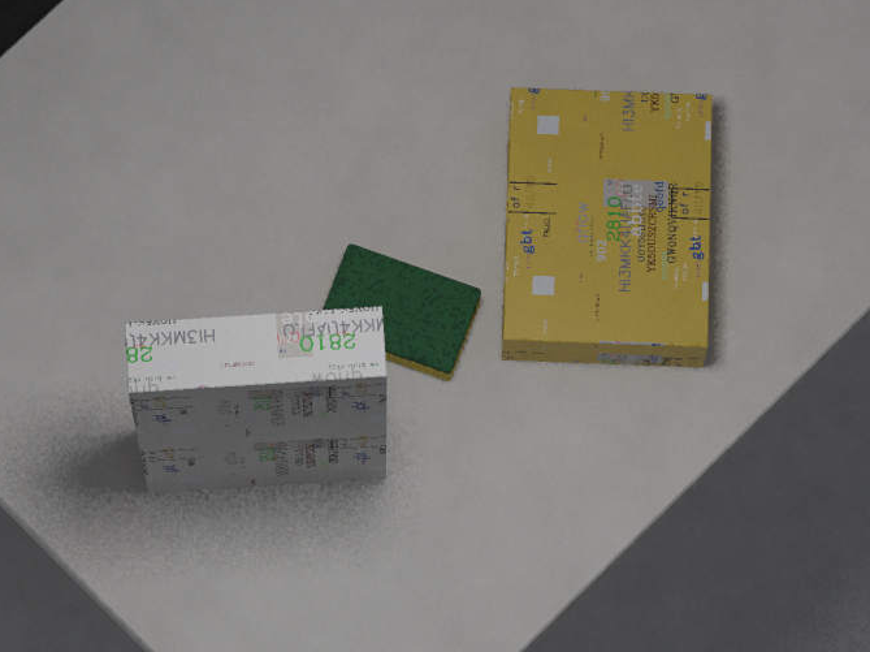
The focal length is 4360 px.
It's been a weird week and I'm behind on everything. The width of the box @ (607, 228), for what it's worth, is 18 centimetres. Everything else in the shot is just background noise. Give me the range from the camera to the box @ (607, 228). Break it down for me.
True span = 18.0 cm (as stated)
Endpoints: (506, 224), (709, 230)
Span in the image = √((709 − 506)² + (230 − 224)²) = 203 px
Distance = focal length × true span ÷ span in the image = 4360 × 18.0 ÷ 203 = 386.6 cm
